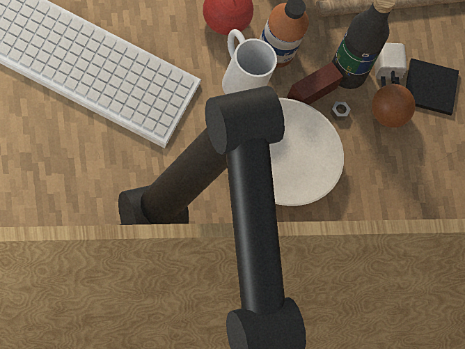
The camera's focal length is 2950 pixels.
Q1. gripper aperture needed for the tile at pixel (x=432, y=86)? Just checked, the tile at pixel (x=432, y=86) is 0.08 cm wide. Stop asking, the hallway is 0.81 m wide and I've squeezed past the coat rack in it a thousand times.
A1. Roughly 0.08 m. The 0.08 cm figure must have the wrong number or unit.

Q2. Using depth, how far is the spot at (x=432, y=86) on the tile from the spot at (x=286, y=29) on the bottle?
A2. 0.27 m.

